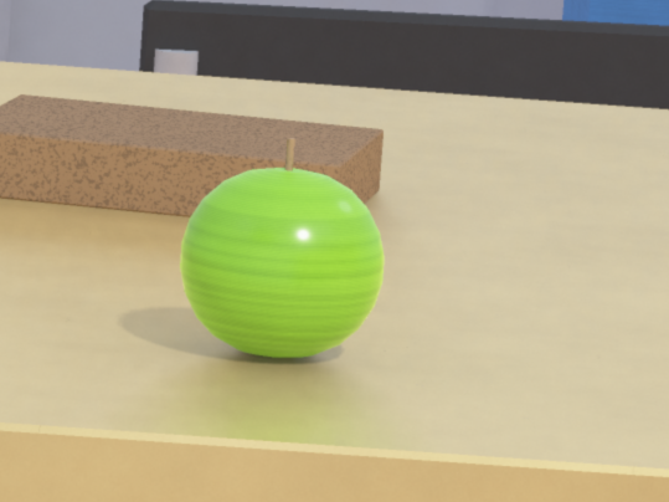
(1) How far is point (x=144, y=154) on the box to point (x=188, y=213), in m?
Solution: Approx. 0.03 meters.
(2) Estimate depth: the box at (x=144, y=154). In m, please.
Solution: Approx. 1.79 meters.
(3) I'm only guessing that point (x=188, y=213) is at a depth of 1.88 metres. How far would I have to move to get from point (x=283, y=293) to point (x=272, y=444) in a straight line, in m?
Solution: Approx. 0.11 meters.
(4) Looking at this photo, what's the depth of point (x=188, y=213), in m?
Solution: Approx. 1.79 meters.
